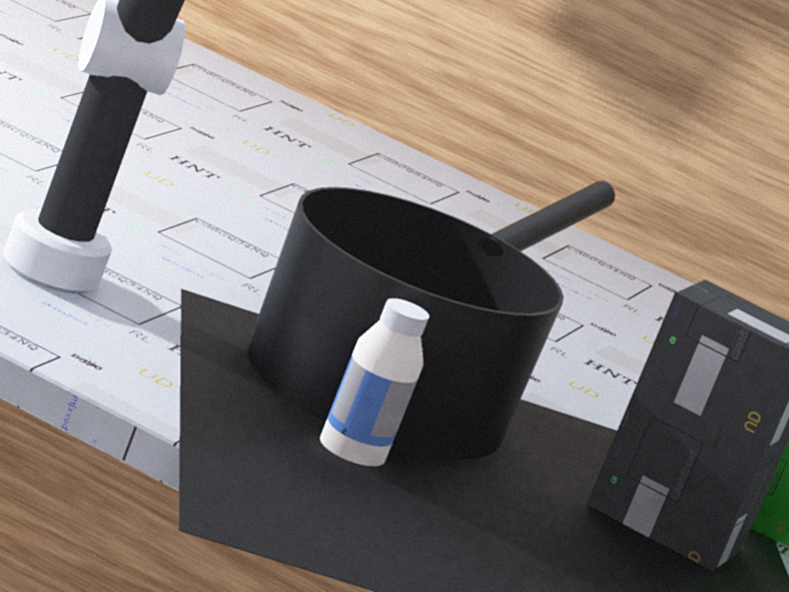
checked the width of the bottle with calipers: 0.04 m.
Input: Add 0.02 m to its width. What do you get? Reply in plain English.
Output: That would be 0.06 m.
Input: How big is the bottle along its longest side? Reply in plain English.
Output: Along its longest axis, the bottle measures 0.1 m.
